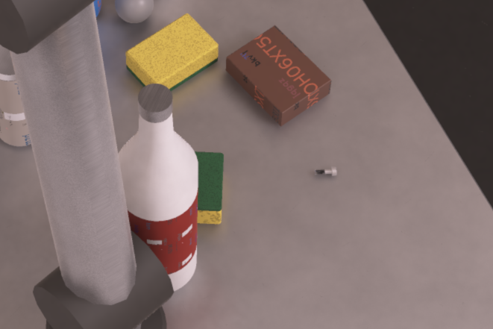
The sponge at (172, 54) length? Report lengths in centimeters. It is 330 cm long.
About 9 cm, going by the photo. Is 330 cm a typo?
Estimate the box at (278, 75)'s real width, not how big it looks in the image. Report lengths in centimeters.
10 cm
